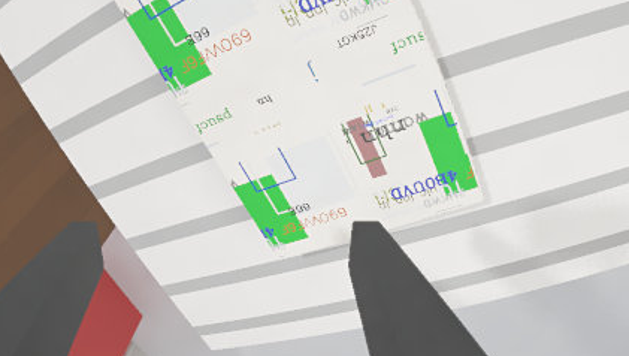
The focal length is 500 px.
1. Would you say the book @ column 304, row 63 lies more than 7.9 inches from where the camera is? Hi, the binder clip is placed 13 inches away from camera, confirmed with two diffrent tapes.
Yes
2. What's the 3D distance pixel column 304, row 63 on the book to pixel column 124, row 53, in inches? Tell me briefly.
~4.6 inches
